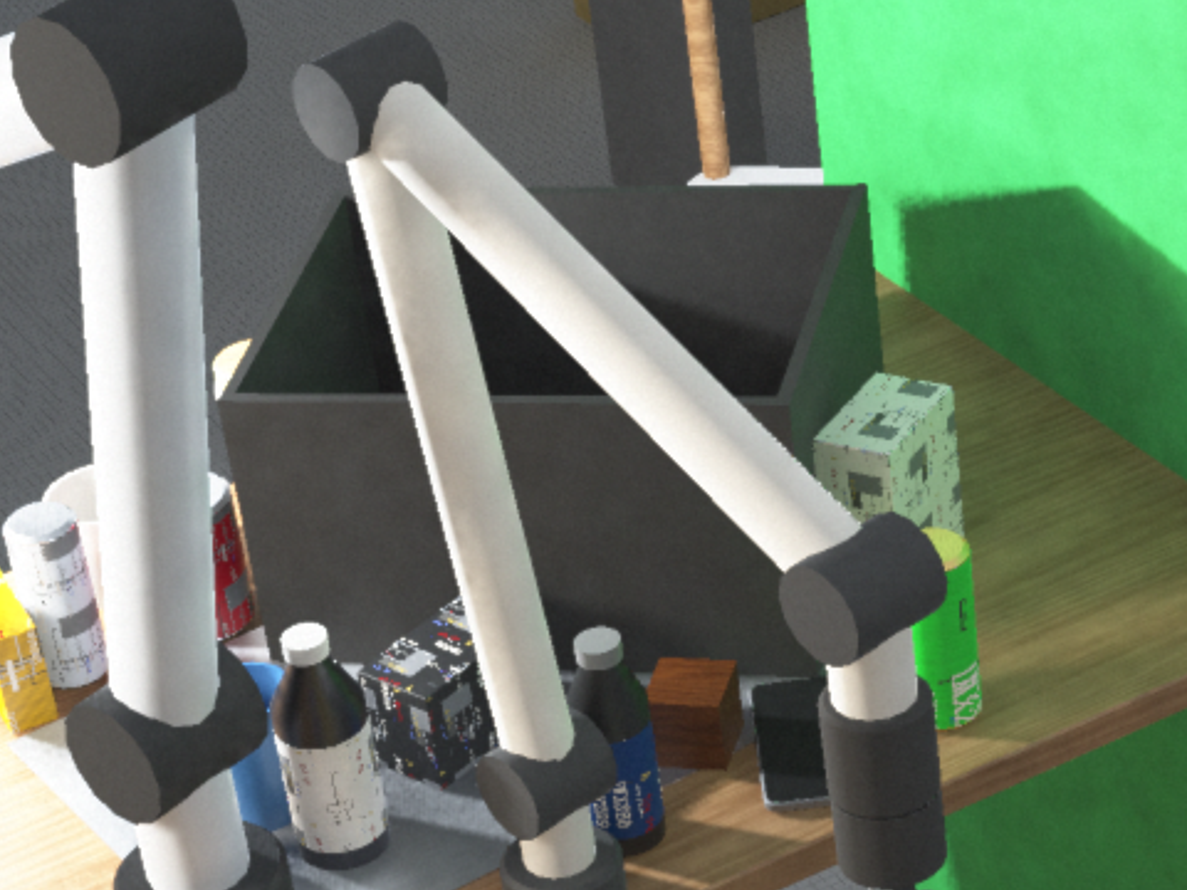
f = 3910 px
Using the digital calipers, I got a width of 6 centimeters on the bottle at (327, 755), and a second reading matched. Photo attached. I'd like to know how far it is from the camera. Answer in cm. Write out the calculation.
Physical size ≈ 6.0 cm (from the question)
Opposite edges: (281, 755), (371, 737)
Apparent size = √((371 - 281)² + (755 - 737)²) = 92 px
Depth = focal length × physical size / apparent size = 3910 × 6.0 / 92 = 255.0 cm
